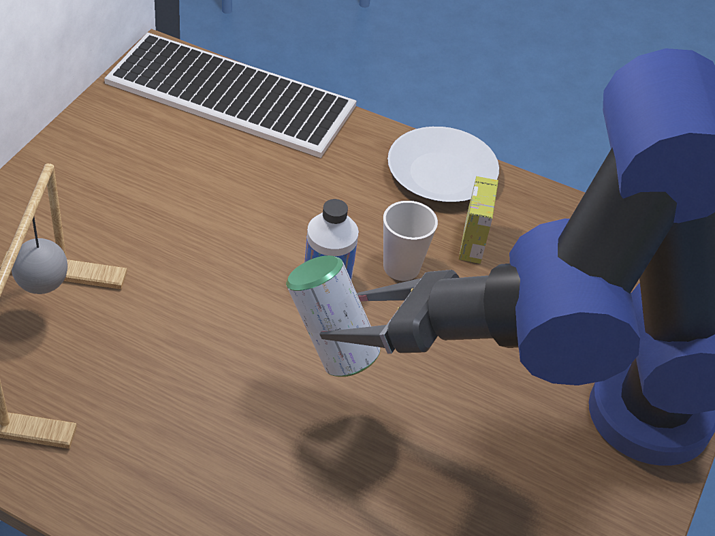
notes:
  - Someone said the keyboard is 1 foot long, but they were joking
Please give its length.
It's 1.2 feet long.
